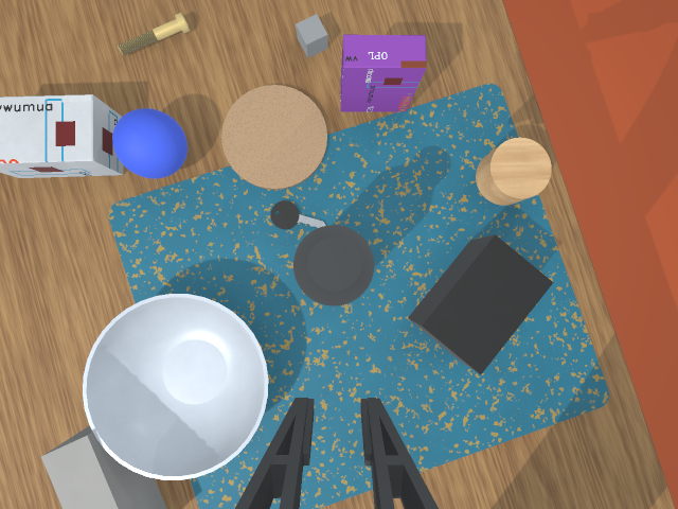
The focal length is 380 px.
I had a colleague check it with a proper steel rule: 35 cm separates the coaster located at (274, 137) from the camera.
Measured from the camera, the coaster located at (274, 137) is 35 cm away.
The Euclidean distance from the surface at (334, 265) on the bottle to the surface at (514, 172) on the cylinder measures 20.4 cm.
